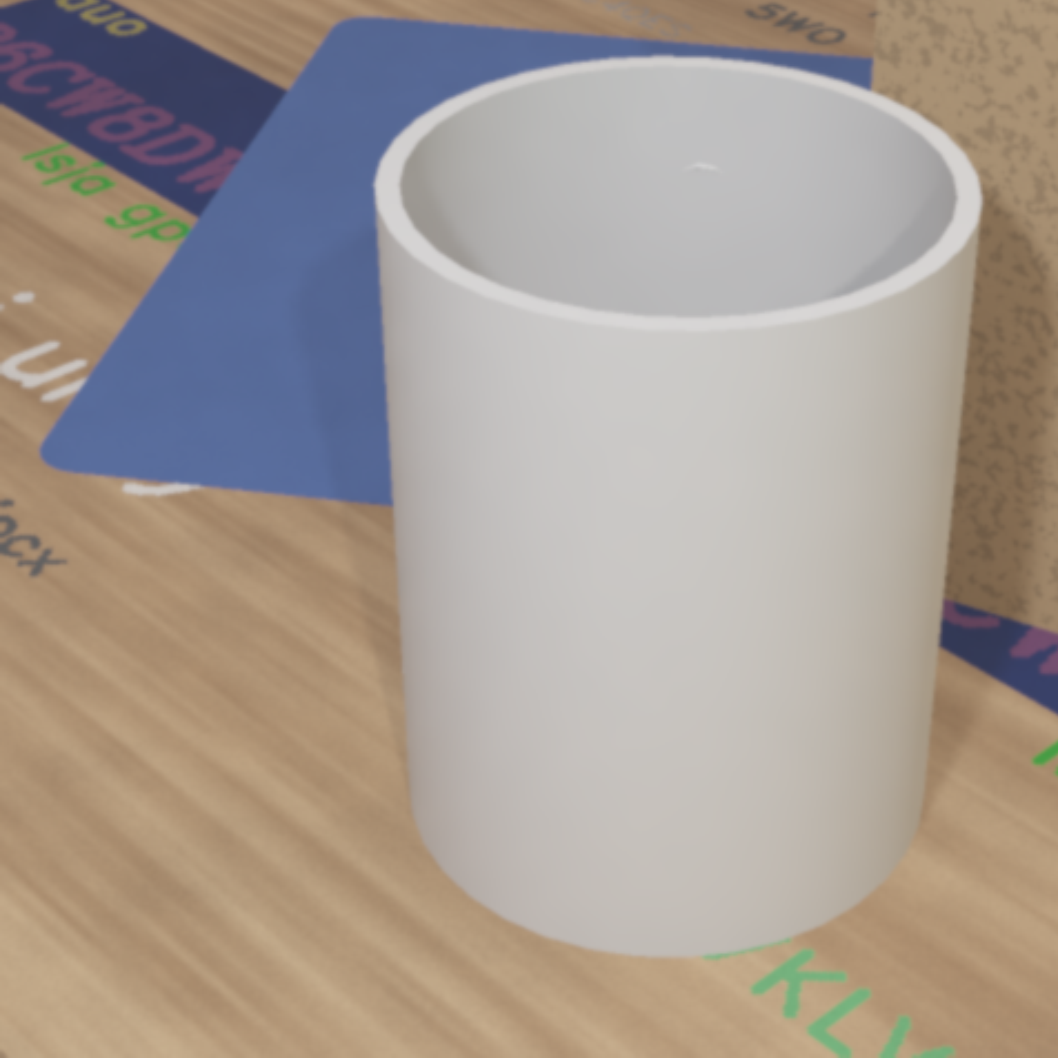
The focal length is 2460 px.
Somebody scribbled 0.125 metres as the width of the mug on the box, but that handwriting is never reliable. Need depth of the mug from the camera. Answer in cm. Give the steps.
True size ≈ 7.2 cm
Endpoints: (394, 507), (950, 507)
Apparent size = 950 - 394 = 556 px
Depth = focal length * true size / apparent size = 2460 * 7.2 / 556 = 31.9 cm
